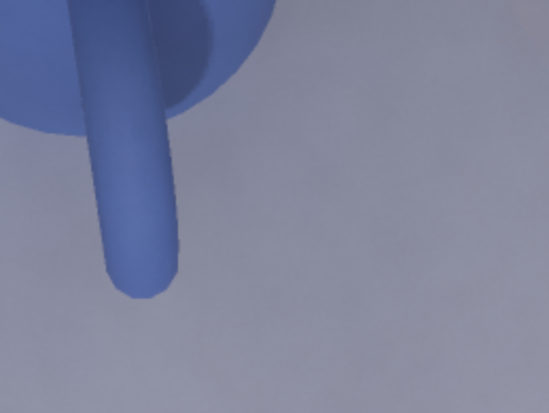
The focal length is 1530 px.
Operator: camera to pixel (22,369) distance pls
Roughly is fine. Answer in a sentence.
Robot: I'd estimate 0.24 m.
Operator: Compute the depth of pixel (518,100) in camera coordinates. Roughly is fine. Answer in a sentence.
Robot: It's roughly 0.26 m from the lens.
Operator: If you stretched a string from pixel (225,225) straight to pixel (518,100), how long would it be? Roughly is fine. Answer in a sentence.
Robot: It's about 0.05 m.
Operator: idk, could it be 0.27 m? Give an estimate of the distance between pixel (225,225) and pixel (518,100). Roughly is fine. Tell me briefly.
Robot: About 0.05 m.
